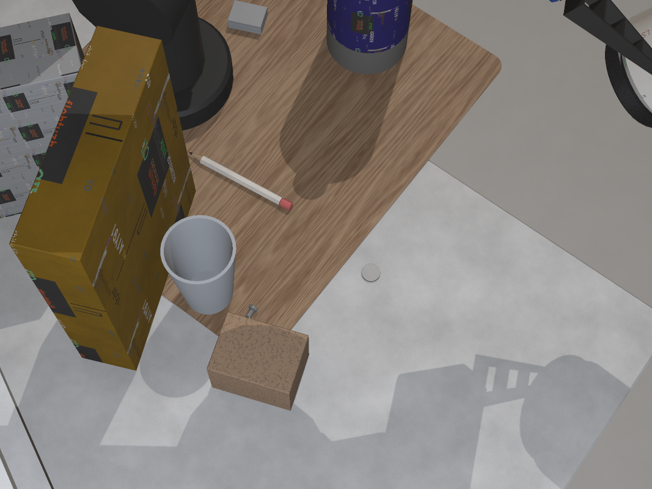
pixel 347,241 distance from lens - 108.4 centimeters
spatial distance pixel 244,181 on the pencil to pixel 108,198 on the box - 29.7 centimeters
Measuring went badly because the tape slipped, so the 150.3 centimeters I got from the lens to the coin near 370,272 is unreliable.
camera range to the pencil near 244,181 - 110.1 centimeters
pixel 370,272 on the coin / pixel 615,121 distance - 109.3 centimeters
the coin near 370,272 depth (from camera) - 107 centimeters
